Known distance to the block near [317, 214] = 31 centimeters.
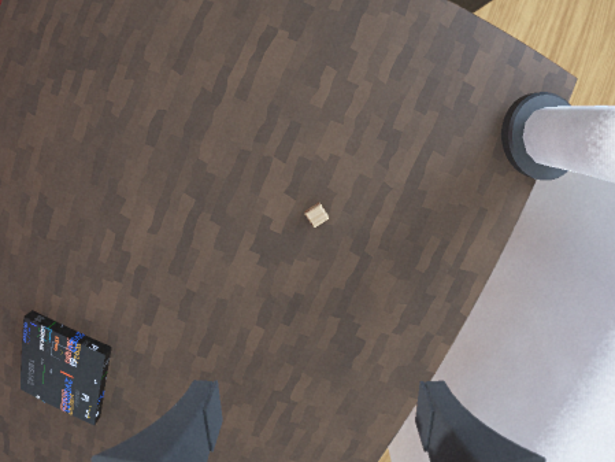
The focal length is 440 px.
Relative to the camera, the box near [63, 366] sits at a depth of 34 centimeters.
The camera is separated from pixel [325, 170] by 31 centimeters.
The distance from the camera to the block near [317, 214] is 31 centimeters.
